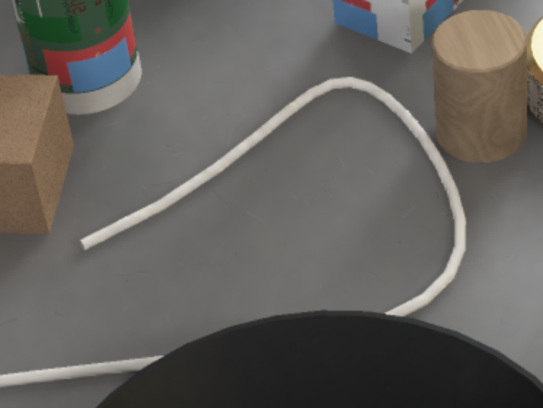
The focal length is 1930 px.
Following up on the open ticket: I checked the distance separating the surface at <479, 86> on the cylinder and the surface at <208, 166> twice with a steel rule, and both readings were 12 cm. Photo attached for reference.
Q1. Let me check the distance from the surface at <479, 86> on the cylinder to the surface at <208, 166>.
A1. 12 cm

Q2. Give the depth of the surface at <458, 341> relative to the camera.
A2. 66.9 cm

